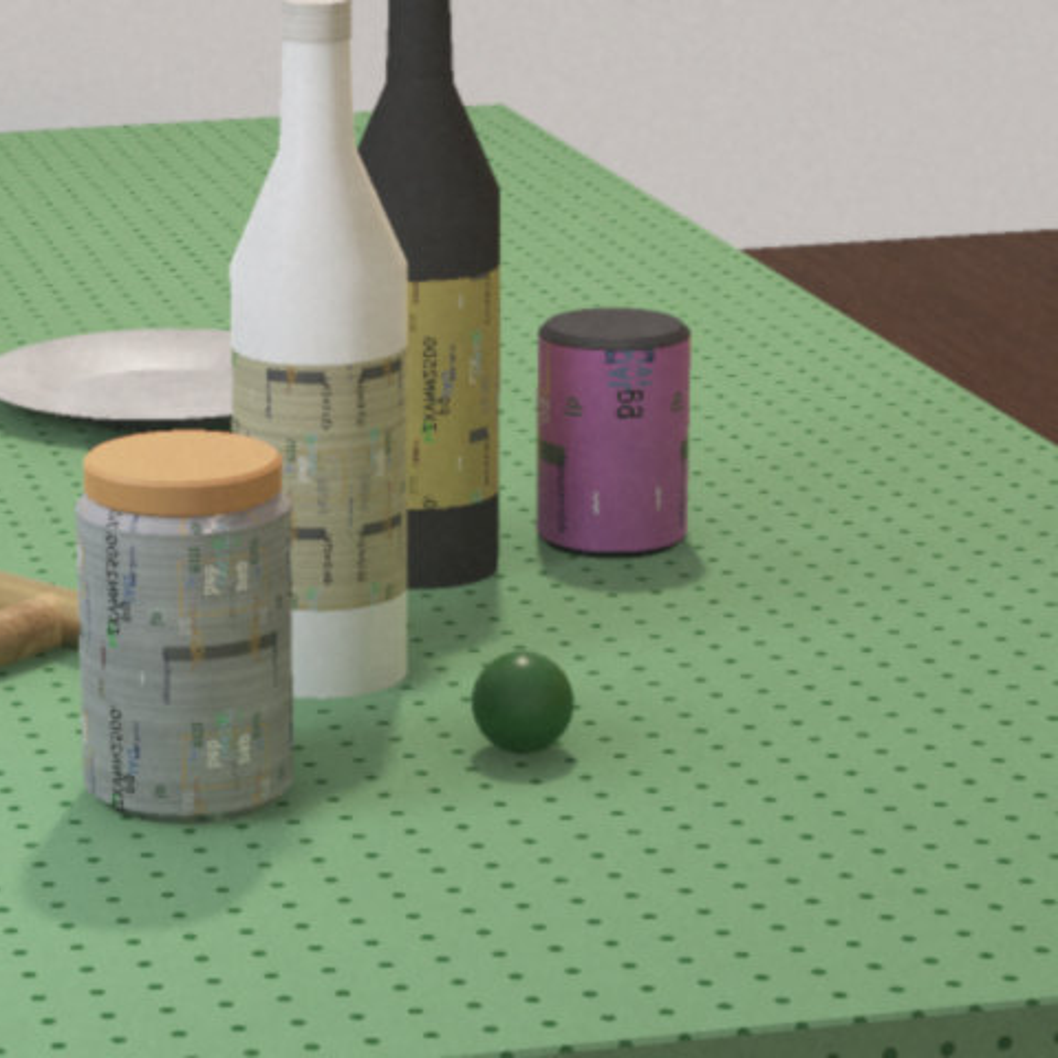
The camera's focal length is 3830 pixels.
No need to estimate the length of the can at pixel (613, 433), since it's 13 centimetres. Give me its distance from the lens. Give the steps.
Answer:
Actual span: about 13.0 cm (your figure)
Edges: (611, 558), (615, 307)
Span in the image = sqrt((615 - 611)^2 + (558 - 307)^2) = 251 px
Distance = focal length * actual span / span in the image = 3830 * 13.0 / 251 = 198.4 cm
